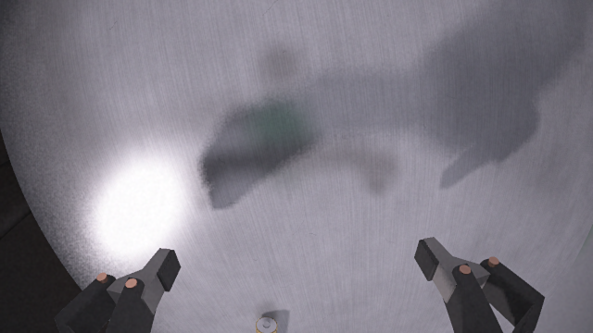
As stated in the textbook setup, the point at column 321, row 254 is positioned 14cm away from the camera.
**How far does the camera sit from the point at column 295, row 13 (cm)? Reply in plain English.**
It's 9.1cm away.

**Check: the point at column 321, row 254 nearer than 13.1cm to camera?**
no

